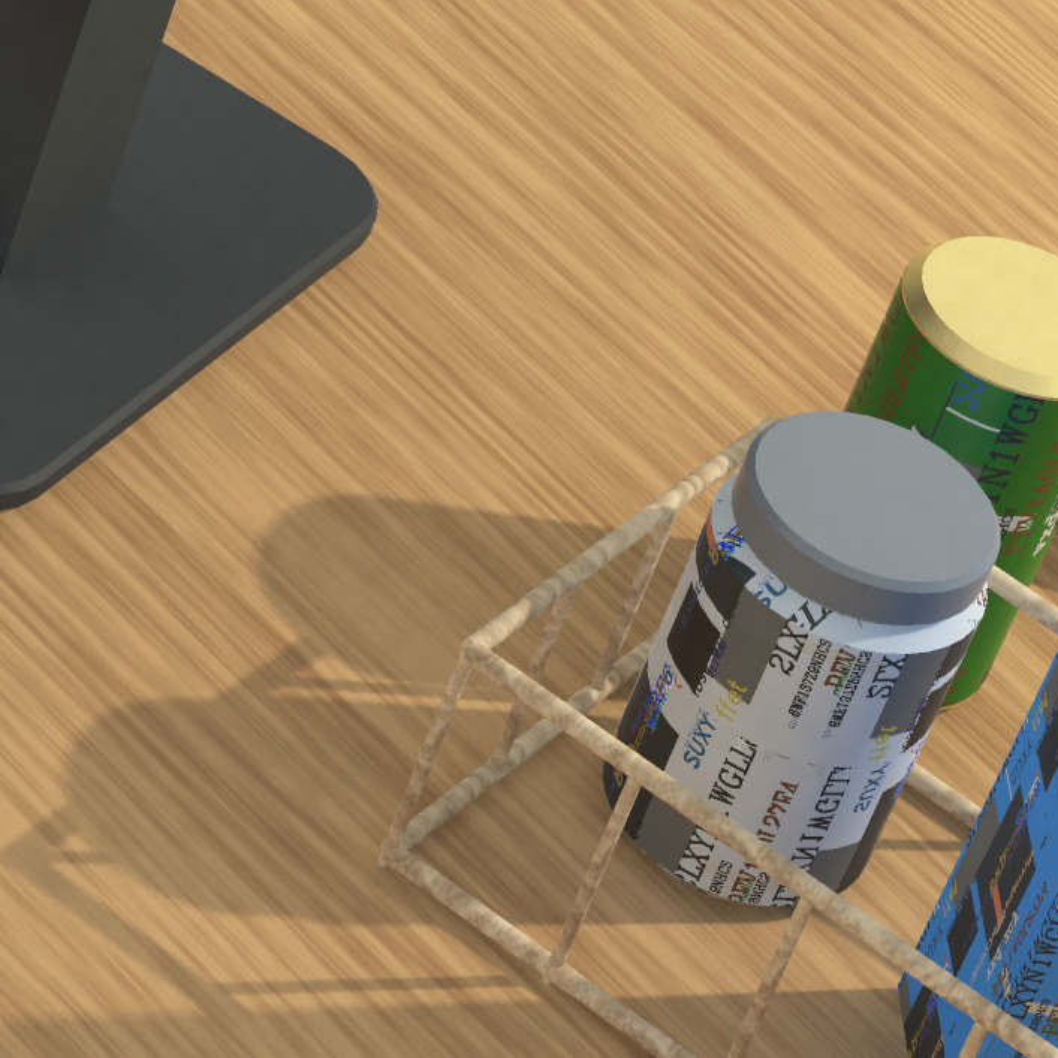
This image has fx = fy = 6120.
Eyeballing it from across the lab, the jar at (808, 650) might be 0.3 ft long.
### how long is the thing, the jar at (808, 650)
Maybe 0.4 ft.

